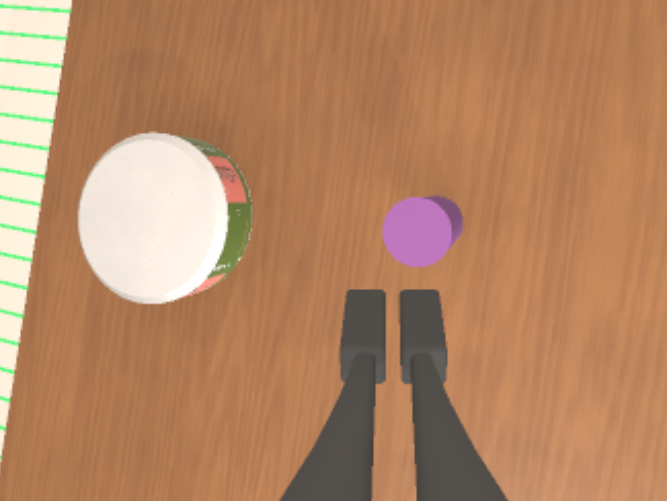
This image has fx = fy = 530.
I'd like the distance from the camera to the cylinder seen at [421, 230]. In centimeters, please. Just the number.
19.1
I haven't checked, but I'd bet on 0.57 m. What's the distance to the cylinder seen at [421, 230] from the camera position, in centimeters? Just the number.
19.1
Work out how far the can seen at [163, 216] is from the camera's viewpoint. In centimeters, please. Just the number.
26.2
